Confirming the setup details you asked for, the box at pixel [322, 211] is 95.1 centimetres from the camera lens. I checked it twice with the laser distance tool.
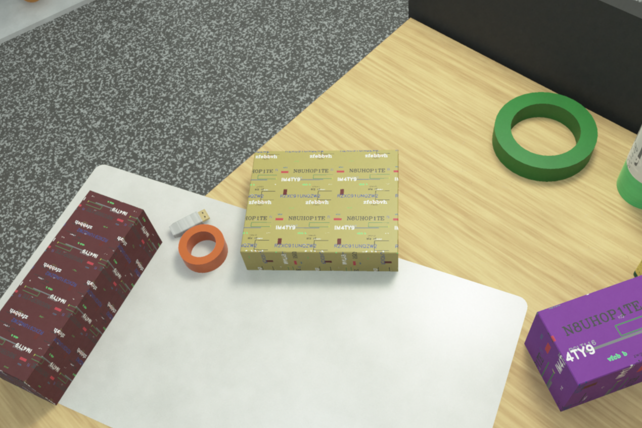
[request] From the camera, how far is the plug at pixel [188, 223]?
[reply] 101.4 centimetres
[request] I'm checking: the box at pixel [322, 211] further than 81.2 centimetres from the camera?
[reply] yes
